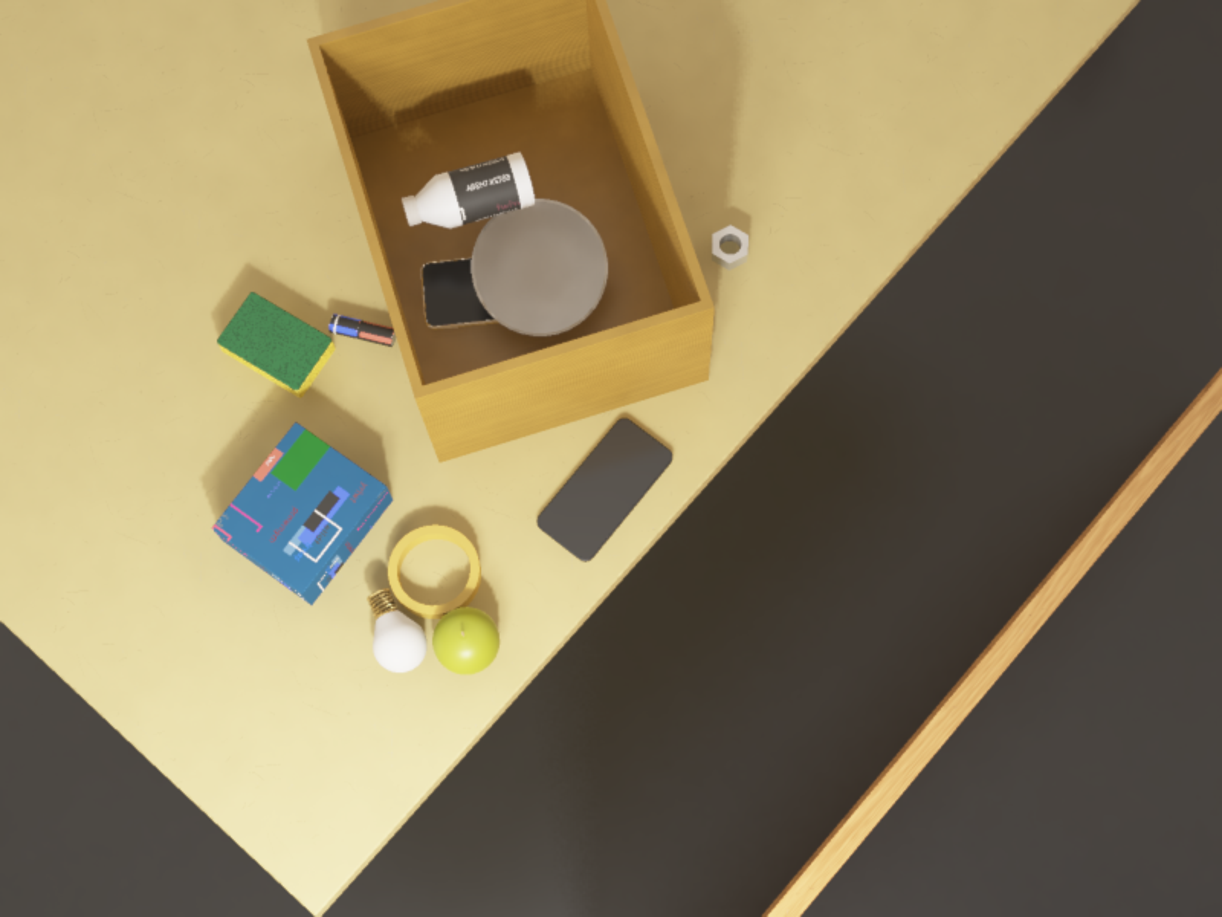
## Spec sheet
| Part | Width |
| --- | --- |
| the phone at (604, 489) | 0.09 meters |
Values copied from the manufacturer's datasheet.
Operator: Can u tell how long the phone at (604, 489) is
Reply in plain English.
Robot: The span of the phone at (604, 489) along its longest direction is 0.19 meters.
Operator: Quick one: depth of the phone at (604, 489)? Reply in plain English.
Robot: Seen from the camera, the phone at (604, 489) lies at a depth of 2.61 meters.
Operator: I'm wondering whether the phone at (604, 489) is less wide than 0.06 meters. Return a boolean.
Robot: false
